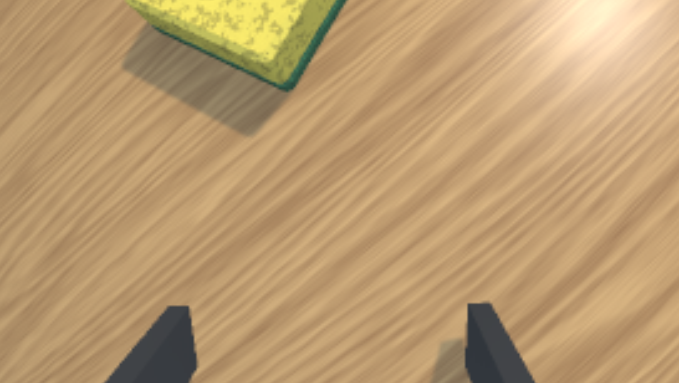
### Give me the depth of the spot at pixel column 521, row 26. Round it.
Depth: 15 cm.

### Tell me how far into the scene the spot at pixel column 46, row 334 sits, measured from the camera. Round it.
The depth is 17 cm.

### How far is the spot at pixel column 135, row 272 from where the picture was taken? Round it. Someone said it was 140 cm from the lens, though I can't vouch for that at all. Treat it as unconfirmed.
Somewhere near 16 cm.

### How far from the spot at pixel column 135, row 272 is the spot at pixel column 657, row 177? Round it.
I get 16 cm.

